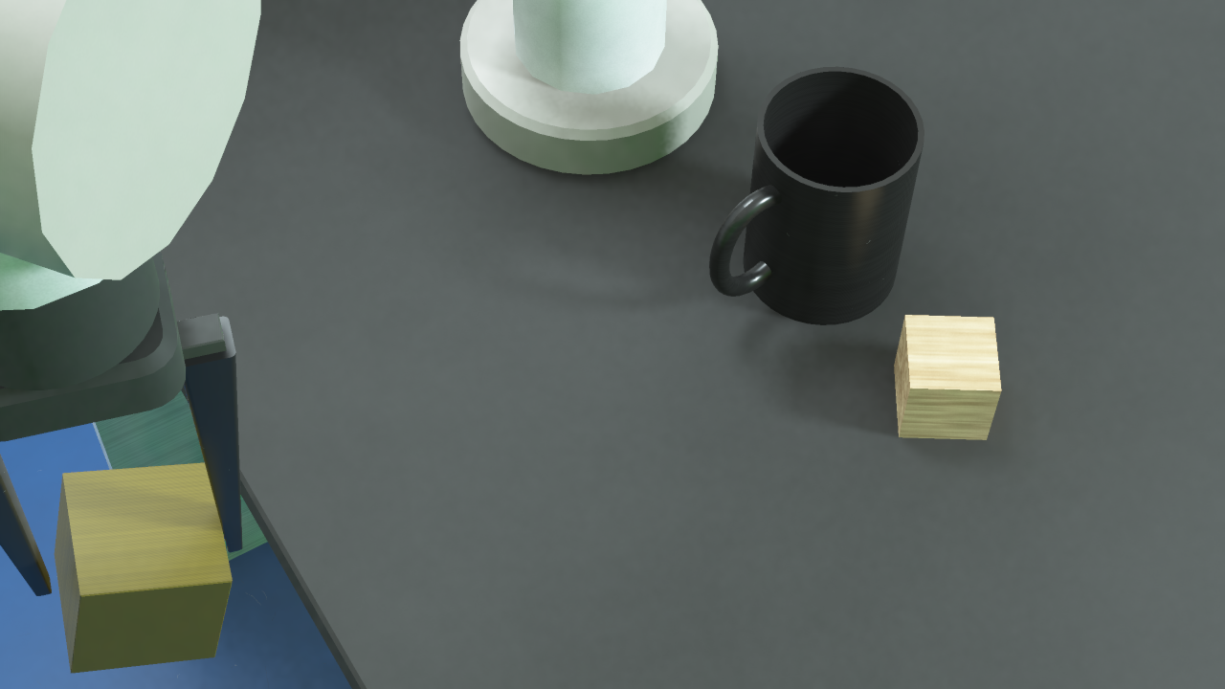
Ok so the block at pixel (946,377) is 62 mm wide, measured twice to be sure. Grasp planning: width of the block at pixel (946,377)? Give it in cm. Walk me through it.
Actual size ≈ 6.2 cm (your figure)
So the width is 6.2 cm.
